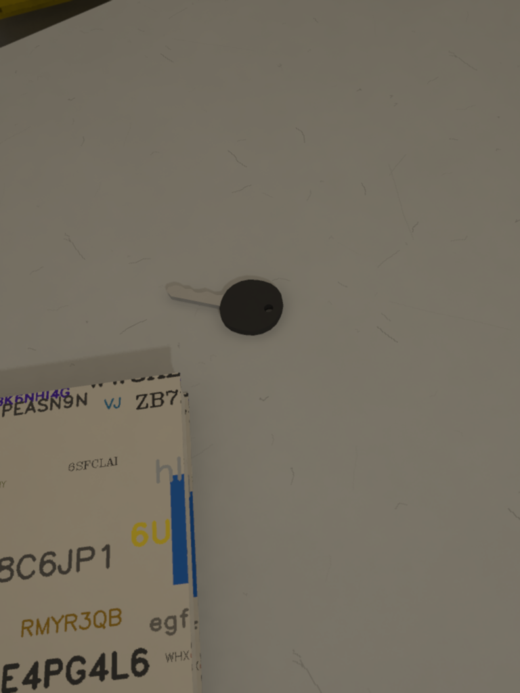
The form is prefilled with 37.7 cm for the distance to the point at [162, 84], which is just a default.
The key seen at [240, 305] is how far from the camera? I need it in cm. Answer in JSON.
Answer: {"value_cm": 34.8}
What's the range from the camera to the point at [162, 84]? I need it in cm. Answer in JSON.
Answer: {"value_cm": 44}
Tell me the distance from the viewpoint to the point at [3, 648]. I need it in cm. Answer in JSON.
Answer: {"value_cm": 26.6}
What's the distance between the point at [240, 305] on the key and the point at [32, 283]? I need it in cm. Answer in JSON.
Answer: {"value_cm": 10.1}
